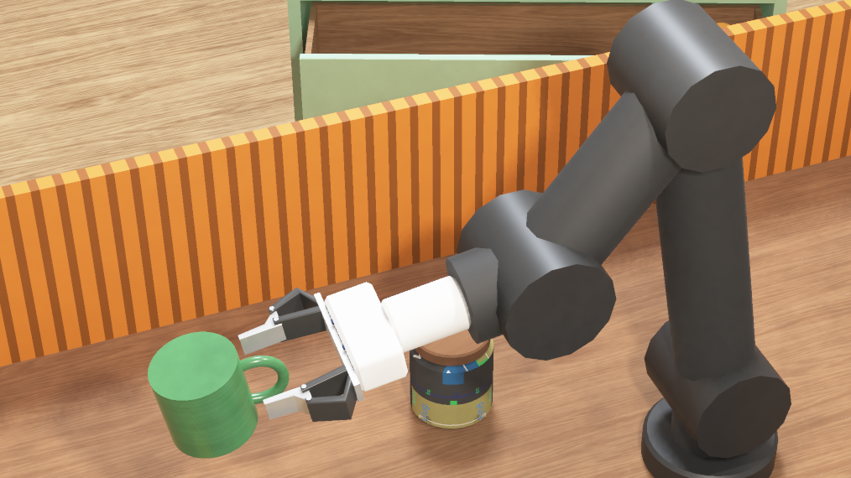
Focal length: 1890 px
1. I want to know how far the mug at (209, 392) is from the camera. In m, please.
The mug at (209, 392) sits 1.59 metres from the camera.
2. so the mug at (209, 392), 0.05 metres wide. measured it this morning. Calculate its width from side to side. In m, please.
The width across the mug at (209, 392) works out to 0.05 metres.
